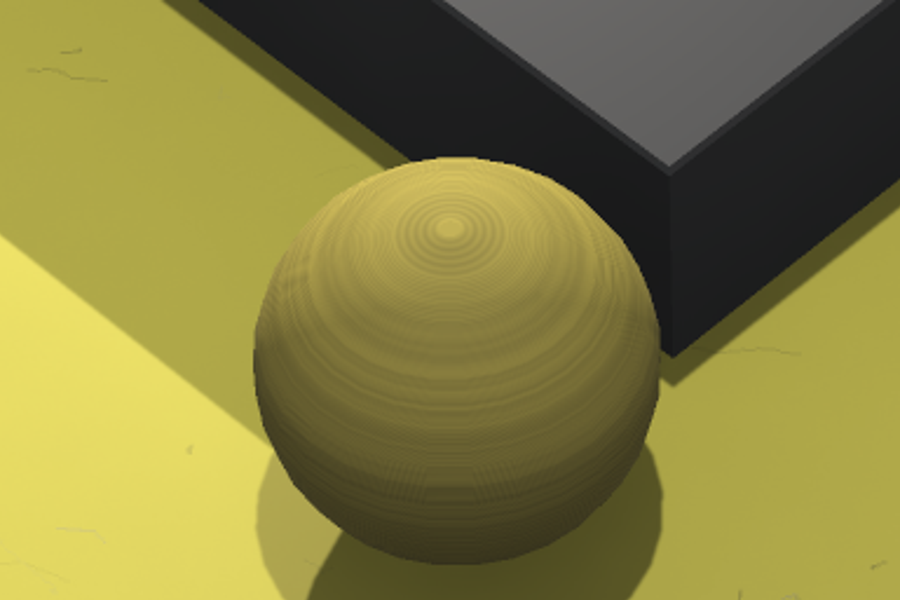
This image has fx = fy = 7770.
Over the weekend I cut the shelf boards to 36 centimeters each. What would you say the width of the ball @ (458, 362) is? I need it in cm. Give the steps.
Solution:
Distance from the camera ≈ 107.0 cm
Edges: (254, 360), (659, 360)
Size in pixels = 659 - 254 = 405 px
Physical size = distance from the camera · size in pixels / focal length = 107.0 · 405 / 7770 = 5.6 cm
